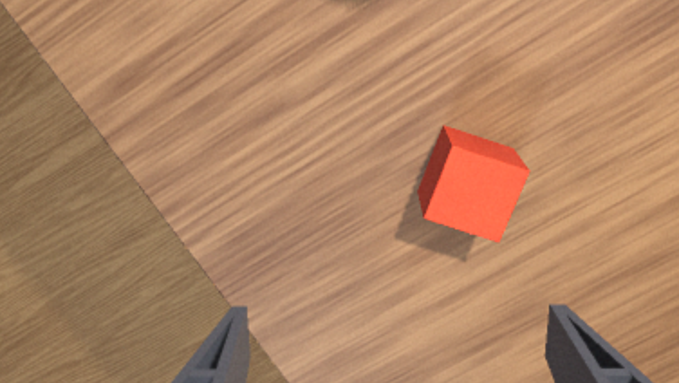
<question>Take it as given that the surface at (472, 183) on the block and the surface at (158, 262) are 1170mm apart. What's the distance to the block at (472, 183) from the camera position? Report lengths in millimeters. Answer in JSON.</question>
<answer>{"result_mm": 345}</answer>
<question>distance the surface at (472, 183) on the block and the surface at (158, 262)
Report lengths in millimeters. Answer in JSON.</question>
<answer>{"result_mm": 1170}</answer>
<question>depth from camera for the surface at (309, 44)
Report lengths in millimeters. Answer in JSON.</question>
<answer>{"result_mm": 364}</answer>
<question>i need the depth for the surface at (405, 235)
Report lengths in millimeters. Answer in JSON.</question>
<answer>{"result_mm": 400}</answer>
